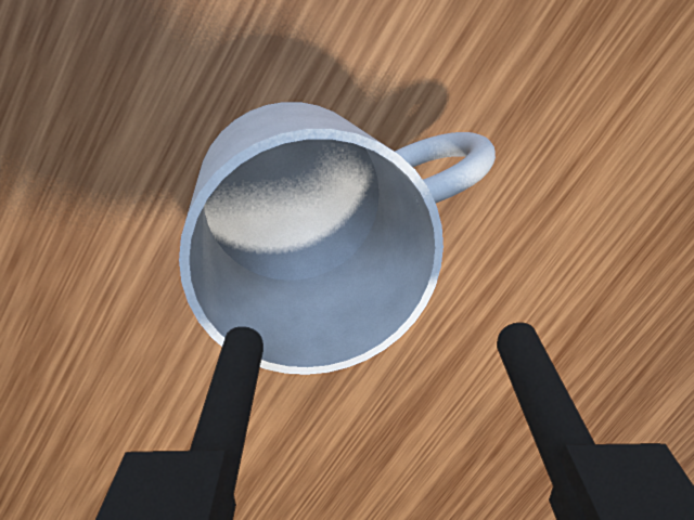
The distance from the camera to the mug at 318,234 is 244 millimeters.
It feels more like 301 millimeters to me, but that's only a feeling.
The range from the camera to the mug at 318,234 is 244 millimeters.
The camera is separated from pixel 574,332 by 308 millimeters.
